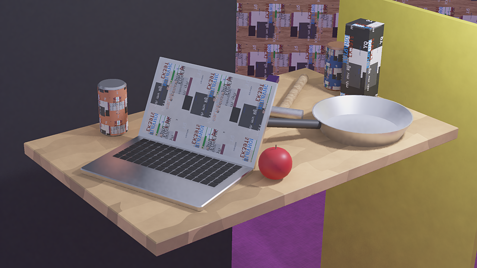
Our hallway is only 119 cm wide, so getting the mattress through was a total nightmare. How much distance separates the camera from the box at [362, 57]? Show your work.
True span ≈ 19.3 cm
Opposite edges: (359, 94), (365, 19)
Span in pixels = √((365 − 359)² + (94 − 19)²) = 75 px
Focal length ≈ 810 px
Distance from the camera = focal length × true span ÷ span in pixels = 810 × 19.3 ÷ 75 = 208.4 cm
